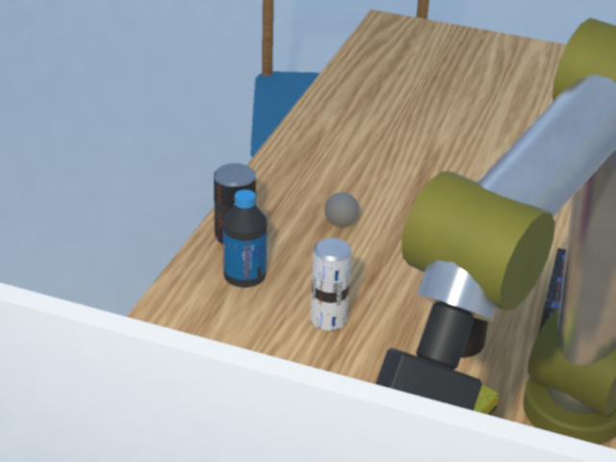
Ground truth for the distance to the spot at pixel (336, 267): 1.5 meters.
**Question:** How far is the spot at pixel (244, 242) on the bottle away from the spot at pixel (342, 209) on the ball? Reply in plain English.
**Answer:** Measured point to point, the spot at pixel (244, 242) on the bottle and the spot at pixel (342, 209) on the ball are 0.21 meters apart.

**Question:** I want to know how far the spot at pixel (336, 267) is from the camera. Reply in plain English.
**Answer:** In camera coordinates, the spot at pixel (336, 267) has a depth of 1.5 meters.

